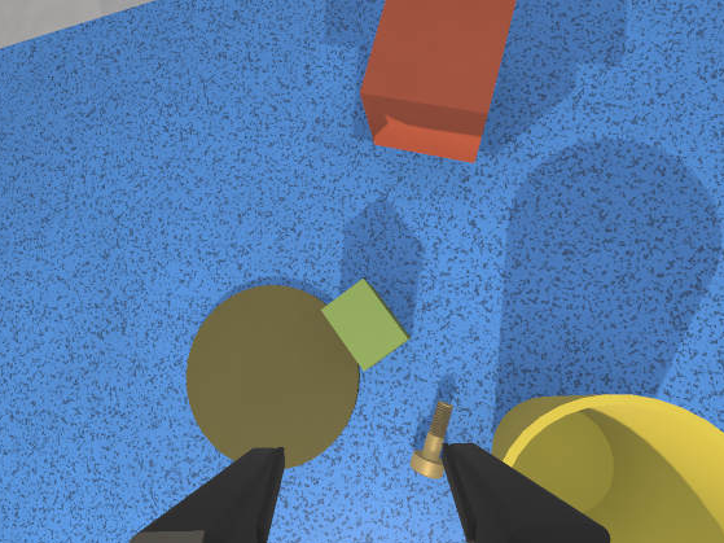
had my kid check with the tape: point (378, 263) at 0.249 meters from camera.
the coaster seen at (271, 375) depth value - 0.245 meters.
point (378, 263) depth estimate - 0.249 meters.
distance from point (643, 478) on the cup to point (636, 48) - 0.214 meters.
